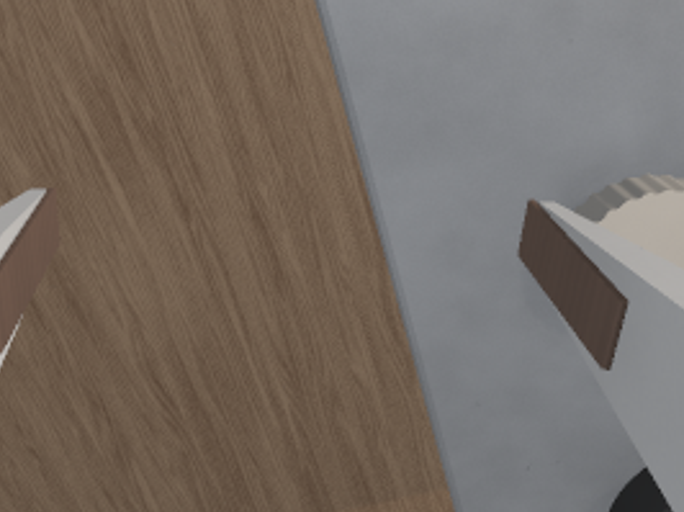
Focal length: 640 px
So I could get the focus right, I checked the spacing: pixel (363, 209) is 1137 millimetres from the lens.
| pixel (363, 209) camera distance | 1137 millimetres |
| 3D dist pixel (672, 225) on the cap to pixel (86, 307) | 1107 millimetres |
